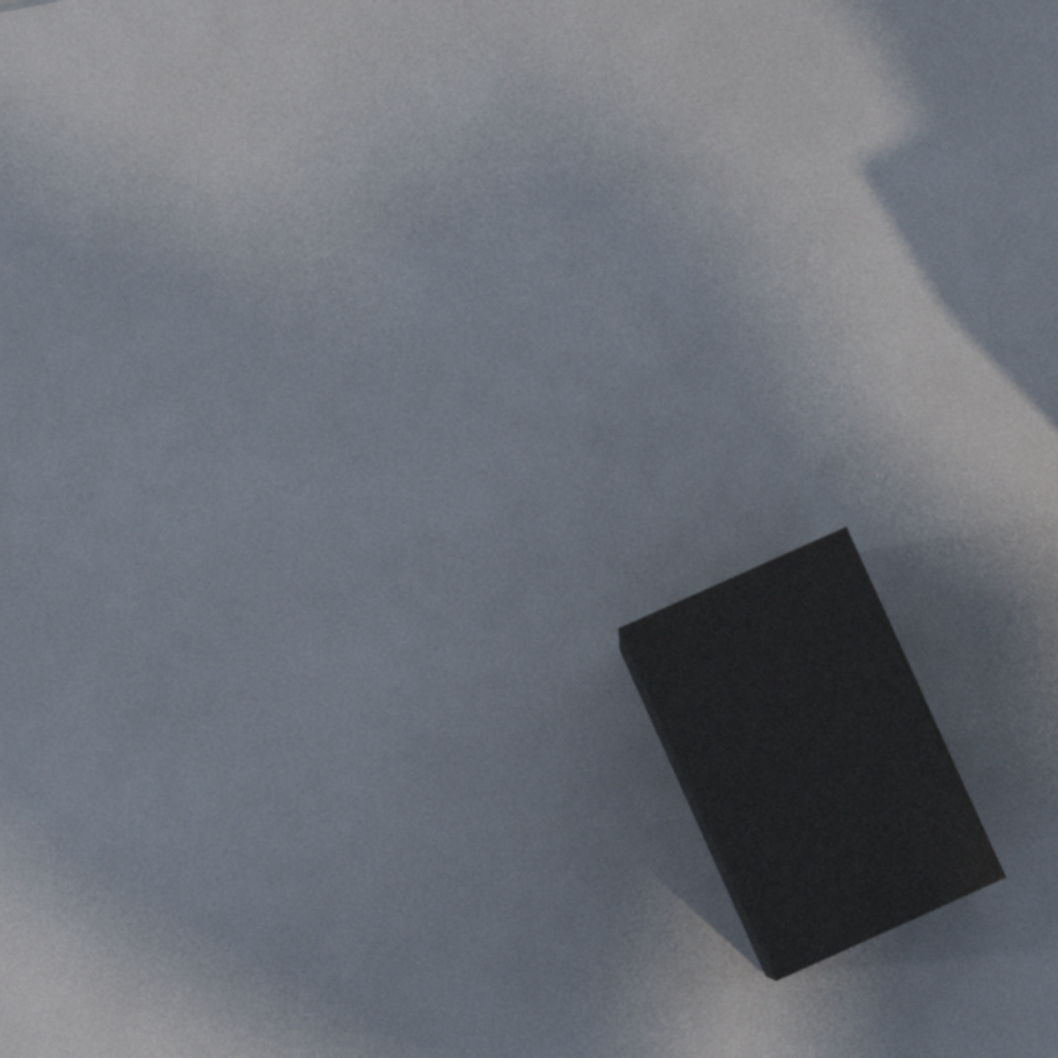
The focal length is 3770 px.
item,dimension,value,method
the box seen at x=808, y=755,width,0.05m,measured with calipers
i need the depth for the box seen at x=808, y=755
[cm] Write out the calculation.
True span ≈ 5.0 cm (your figure)
Edge pixels: (691, 807), (924, 702)
Span in the image = √((924 - 691)² + (807 - 702)²) = 256 px
Distance = focal length × true span / span in the image = 3770 × 5.0 / 256 = 73.6 cm
